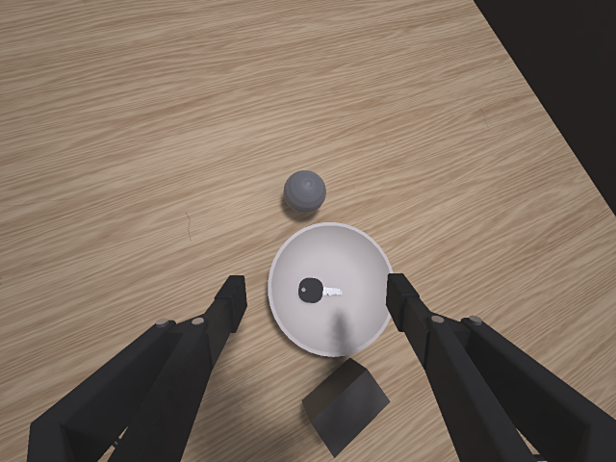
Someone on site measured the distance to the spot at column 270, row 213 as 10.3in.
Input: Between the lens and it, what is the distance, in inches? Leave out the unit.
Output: 10.3
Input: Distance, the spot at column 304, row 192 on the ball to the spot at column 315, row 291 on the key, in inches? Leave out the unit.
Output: 3.5
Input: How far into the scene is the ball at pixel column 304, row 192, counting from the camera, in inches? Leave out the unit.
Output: 9.1
